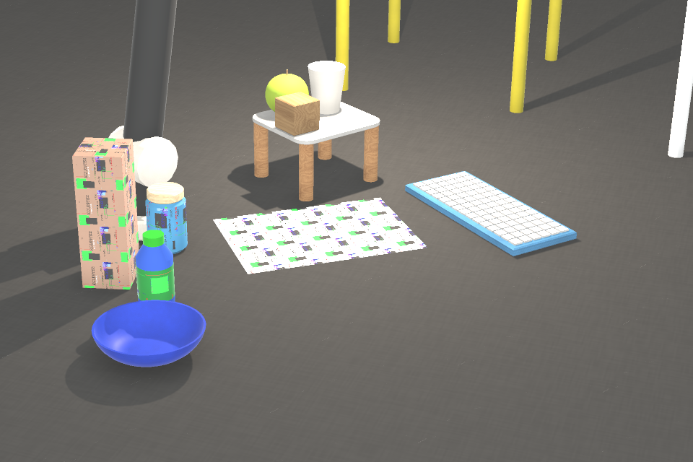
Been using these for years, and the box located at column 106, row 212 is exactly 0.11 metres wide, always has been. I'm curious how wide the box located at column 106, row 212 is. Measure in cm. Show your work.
Real size: about 11.0 cm (as stated)
There's nothing to calculate: the width is 11.0 cm.
